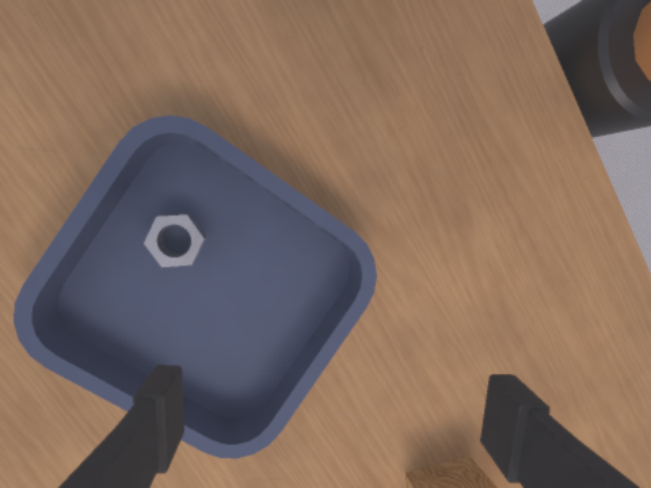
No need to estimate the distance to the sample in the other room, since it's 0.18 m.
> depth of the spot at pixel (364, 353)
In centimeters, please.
22 cm
